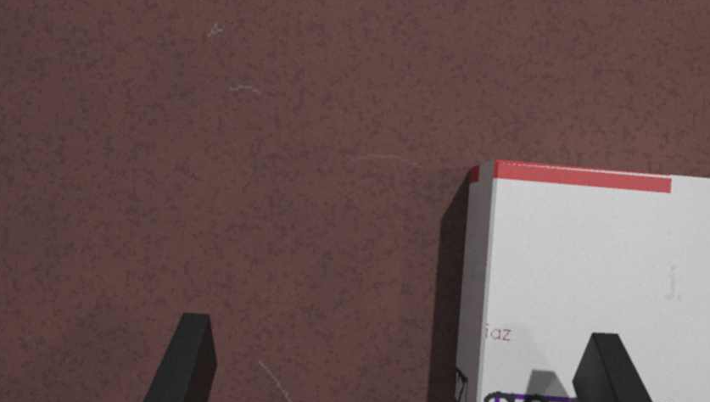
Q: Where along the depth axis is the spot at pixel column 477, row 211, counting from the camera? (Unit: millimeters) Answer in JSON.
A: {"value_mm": 151}
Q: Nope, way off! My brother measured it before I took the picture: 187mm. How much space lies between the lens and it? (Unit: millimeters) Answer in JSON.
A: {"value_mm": 187}
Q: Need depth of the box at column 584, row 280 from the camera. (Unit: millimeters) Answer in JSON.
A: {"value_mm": 173}
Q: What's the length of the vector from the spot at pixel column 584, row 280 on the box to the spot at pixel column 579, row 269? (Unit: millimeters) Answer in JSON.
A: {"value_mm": 4}
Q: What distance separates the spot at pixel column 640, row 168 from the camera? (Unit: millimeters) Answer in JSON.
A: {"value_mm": 205}
